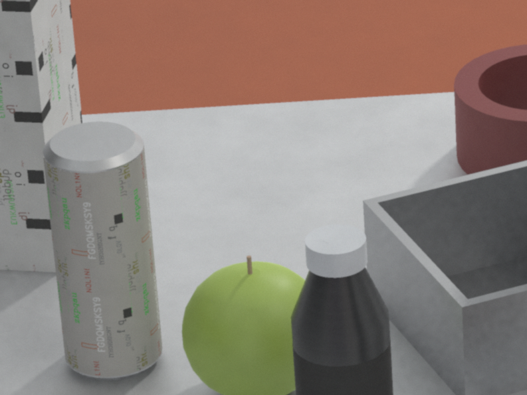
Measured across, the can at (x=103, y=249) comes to 0.05 meters.
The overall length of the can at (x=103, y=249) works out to 0.14 meters.
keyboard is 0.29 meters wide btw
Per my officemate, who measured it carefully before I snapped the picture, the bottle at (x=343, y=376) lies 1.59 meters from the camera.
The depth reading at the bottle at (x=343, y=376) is 1.59 meters.
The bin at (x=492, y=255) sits 1.83 meters from the camera.
